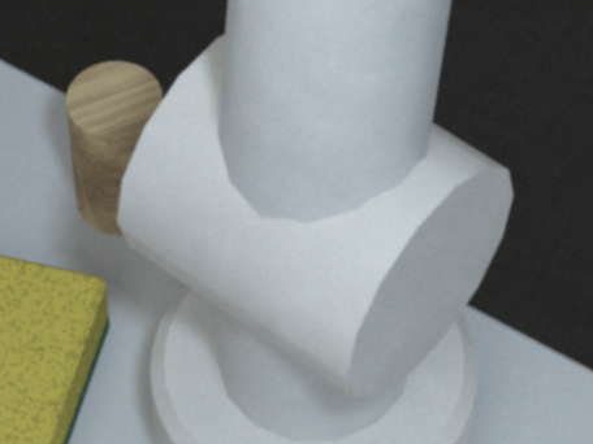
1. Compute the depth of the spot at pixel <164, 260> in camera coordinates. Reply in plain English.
Relative to the camera, the spot at pixel <164, 260> sits at a depth of 0.806 m.
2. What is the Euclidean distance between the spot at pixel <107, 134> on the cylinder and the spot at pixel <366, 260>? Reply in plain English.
A string stretched from the spot at pixel <107, 134> on the cylinder to the spot at pixel <366, 260> would measure 0.153 m.
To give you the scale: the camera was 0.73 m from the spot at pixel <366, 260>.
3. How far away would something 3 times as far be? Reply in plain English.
That would be 2.19 m.
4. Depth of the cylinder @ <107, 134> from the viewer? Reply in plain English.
The cylinder @ <107, 134> sits 0.855 m from the camera.
